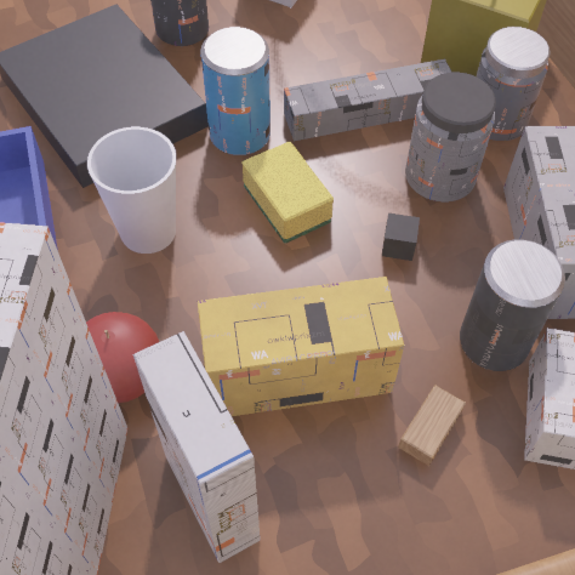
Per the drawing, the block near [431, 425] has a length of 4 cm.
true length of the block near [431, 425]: 4 cm
